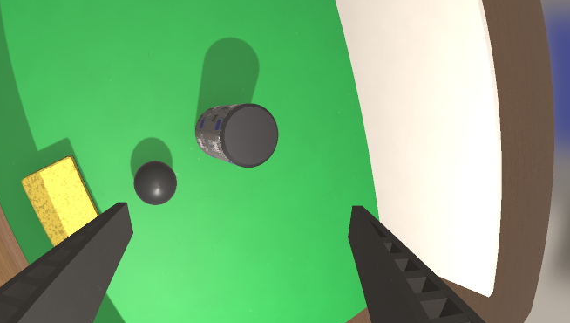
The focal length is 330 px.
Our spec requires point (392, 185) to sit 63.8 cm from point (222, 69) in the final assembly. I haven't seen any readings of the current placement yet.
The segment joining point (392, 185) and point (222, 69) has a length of 51.2 cm.
